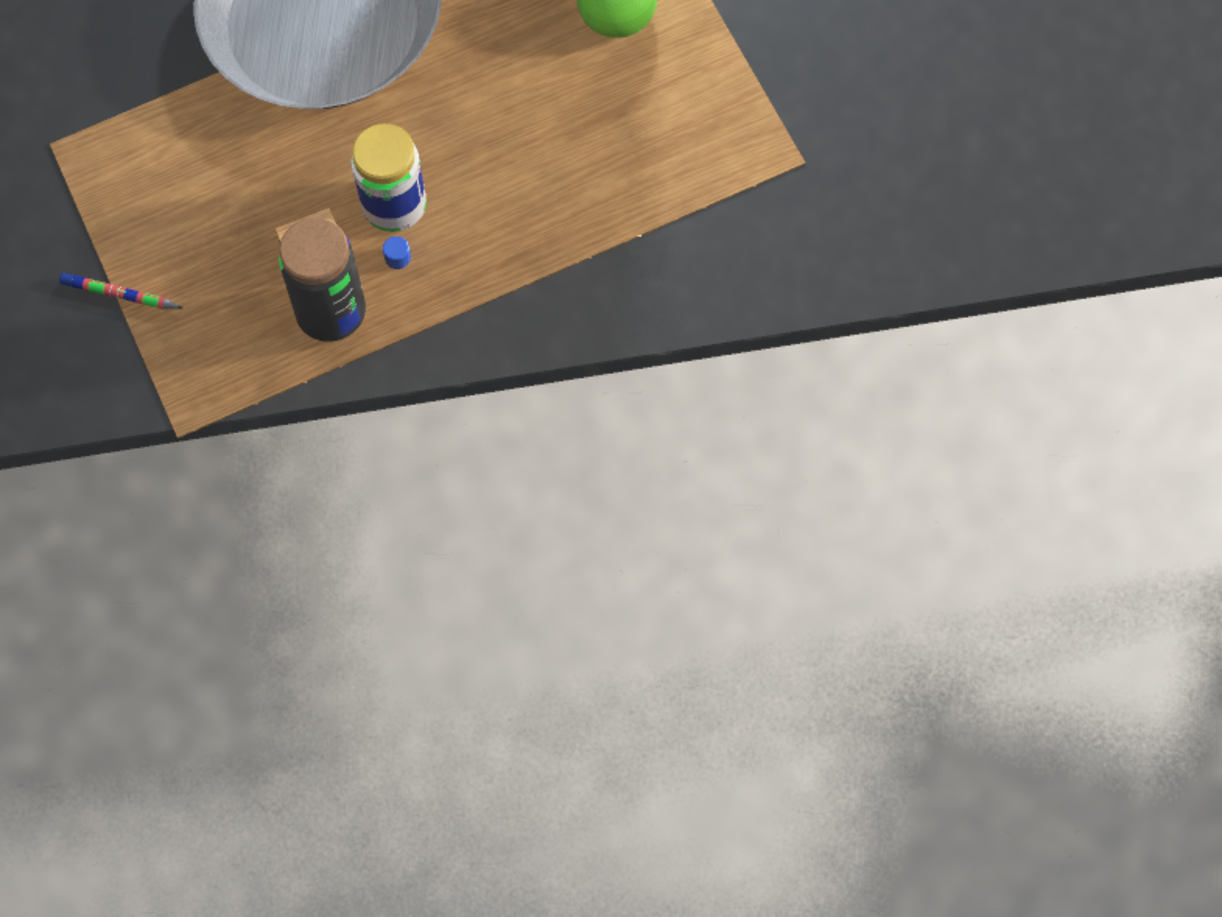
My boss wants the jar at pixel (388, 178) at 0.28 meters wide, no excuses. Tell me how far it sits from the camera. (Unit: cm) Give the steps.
True span ~ 6.1 cm
Edges: (355, 183), (421, 171)
Span in the image = sqrt((421 - 355)**2 + (183 - 171)**2) = 67 px
Focal length ~ 2700 px
Depth = focal length * true span / span in the image = 2700 * 6.1 / 67 = 245.8 cm
